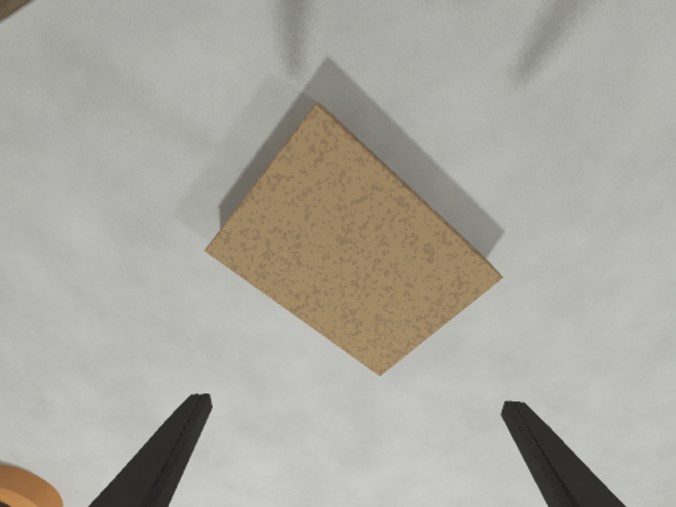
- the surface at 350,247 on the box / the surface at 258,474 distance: 25 cm.
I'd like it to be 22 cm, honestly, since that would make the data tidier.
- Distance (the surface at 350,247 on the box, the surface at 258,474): 25 cm.
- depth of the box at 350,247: 17 cm.
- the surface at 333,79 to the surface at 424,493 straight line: 34 cm.
